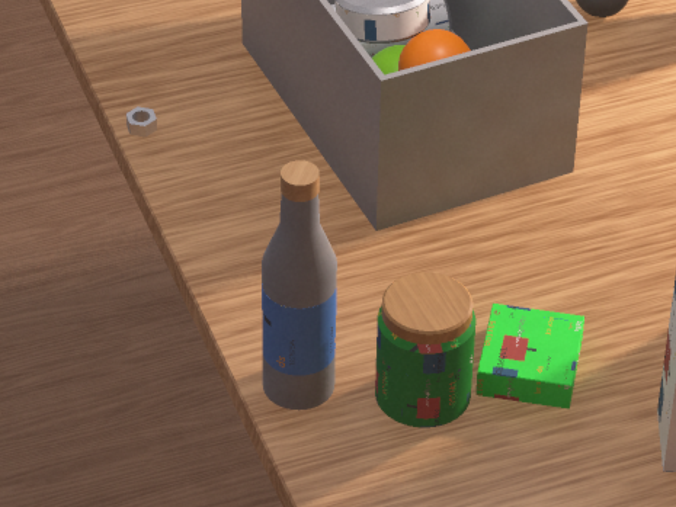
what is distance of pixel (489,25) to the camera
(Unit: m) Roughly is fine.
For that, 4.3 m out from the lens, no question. Seen from the camera, pixel (489,25) lies at a depth of 4.3 m.
